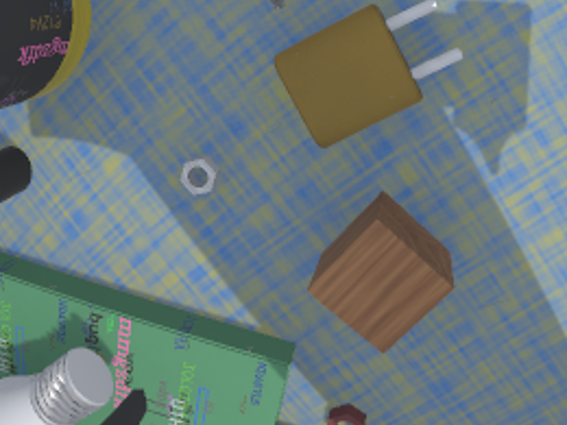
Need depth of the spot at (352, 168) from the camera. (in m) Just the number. 0.235
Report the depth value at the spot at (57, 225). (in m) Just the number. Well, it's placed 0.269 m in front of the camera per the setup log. 0.269
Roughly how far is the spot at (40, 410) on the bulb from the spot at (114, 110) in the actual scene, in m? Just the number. 0.122
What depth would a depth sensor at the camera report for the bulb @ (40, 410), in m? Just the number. 0.237
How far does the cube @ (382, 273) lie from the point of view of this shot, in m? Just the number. 0.208
